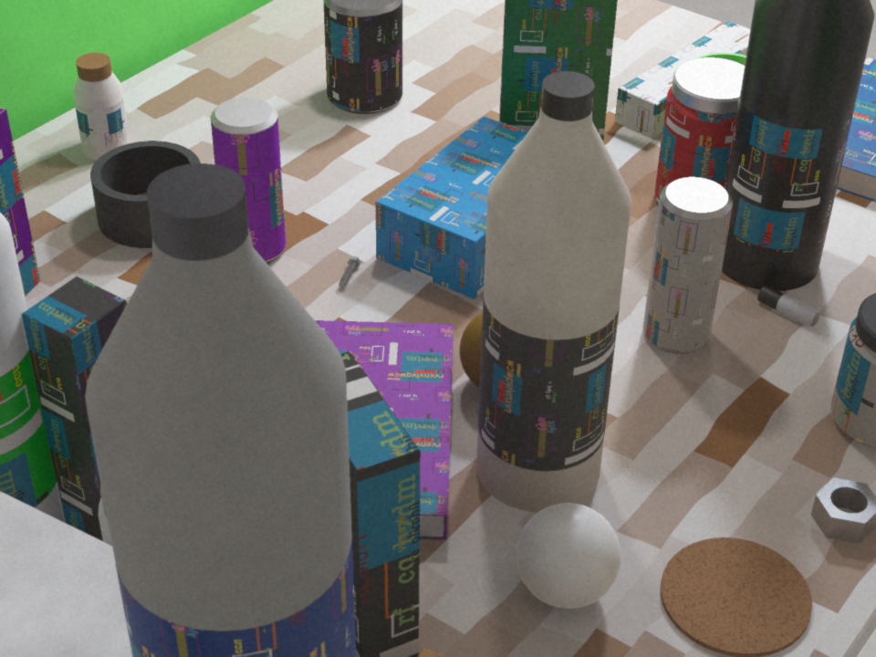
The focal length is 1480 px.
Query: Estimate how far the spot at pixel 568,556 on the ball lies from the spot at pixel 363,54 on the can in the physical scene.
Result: about 62.8 cm
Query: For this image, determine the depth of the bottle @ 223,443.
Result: about 46.8 cm
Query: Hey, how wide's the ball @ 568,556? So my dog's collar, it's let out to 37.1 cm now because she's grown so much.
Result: about 6.4 cm
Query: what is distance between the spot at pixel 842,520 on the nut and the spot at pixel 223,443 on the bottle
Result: about 63.1 cm
